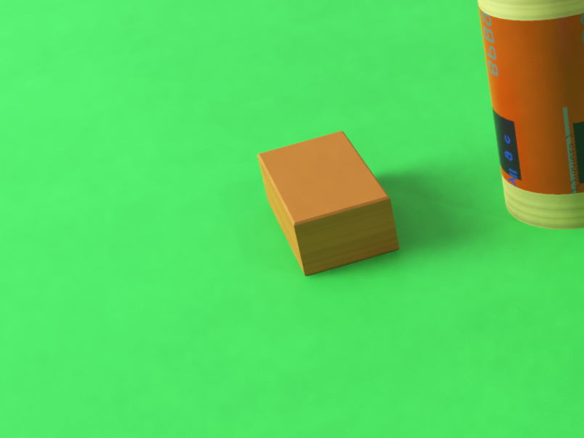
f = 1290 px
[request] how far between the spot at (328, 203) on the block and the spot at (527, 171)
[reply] ~7.5 cm
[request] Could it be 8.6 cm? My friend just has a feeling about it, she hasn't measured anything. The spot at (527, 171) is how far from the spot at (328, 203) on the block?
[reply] ~7.5 cm
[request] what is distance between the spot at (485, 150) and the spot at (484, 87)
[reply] ~6.8 cm
